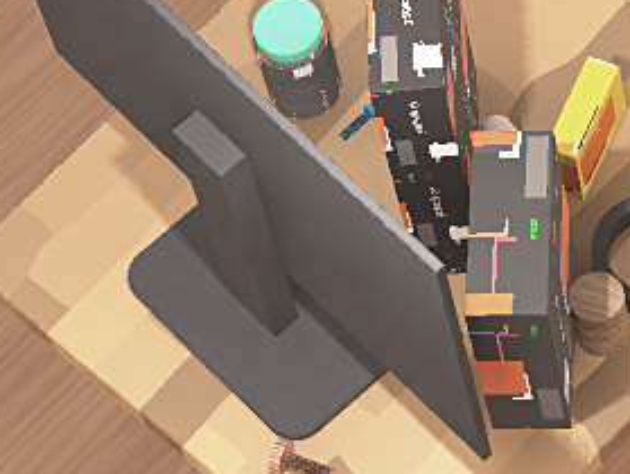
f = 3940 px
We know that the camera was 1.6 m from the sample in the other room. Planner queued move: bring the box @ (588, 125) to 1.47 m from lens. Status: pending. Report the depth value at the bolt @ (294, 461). 3.06 m
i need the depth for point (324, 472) 3.05 m
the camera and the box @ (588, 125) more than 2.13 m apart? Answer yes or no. Yes
